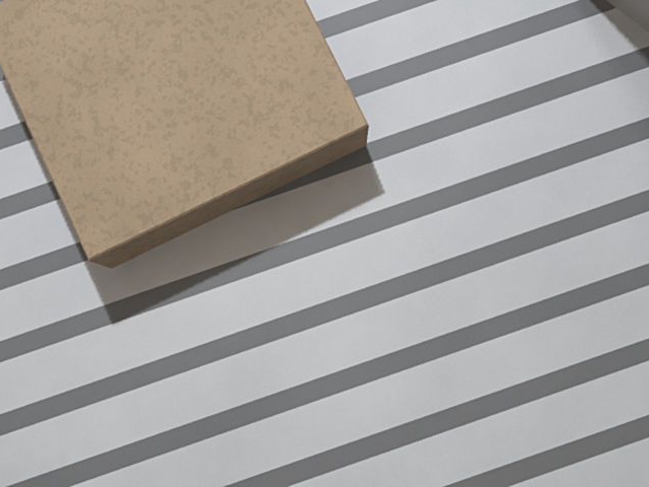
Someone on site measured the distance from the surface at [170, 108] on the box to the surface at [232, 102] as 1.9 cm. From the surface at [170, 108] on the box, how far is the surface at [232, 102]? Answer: 1.9 cm.
